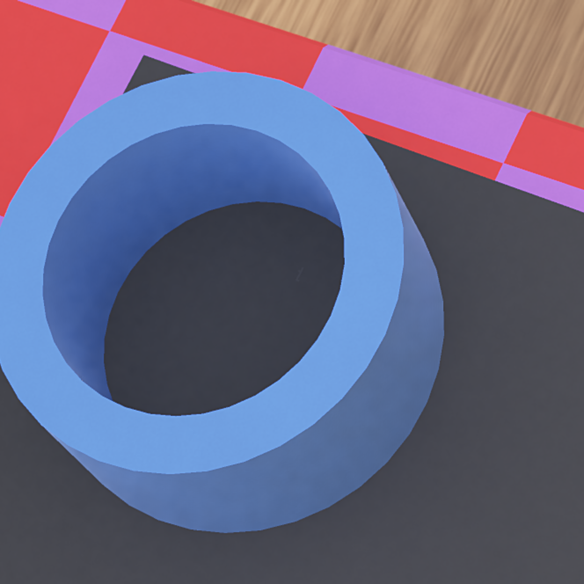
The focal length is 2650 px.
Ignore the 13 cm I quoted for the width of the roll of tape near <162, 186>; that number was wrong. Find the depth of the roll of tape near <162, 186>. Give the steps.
Real size: about 11.4 cm
Opposite edges: (60, 137), (385, 463)
Size in pixels = sqrt((385 - 60)^2 + (463 - 137)^2) = 460 px
Depth = focal length * real size / size in pixels = 2650 * 11.4 / 460 = 65.7 cm
